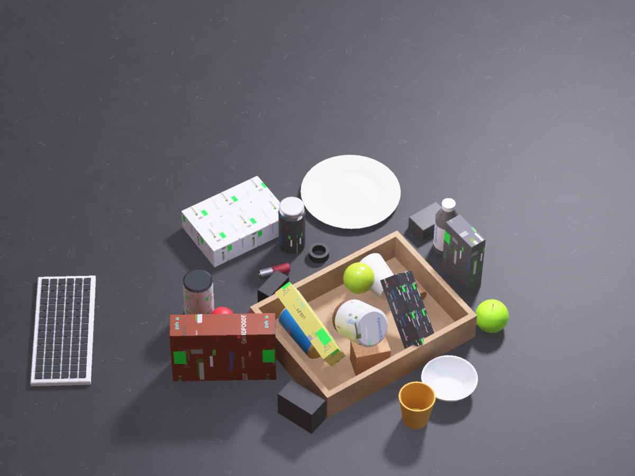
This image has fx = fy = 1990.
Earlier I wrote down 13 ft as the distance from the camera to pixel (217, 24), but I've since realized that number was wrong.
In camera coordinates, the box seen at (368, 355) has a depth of 14 ft.
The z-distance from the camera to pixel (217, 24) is 17 ft.
